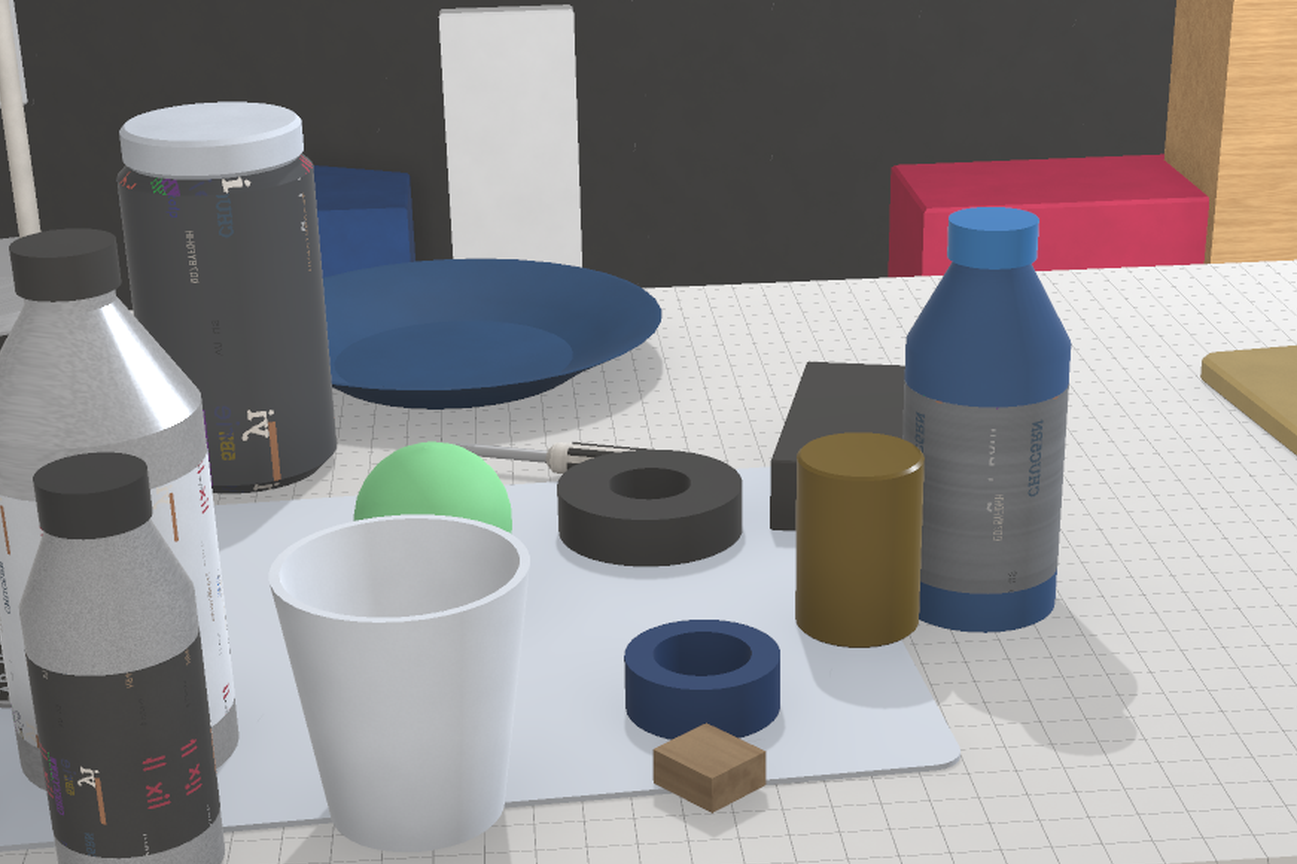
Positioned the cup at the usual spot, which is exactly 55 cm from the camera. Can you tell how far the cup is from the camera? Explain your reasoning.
Depth = 55.0 cm (given)
No estimate is needed, so the answer is 55.0 cm.
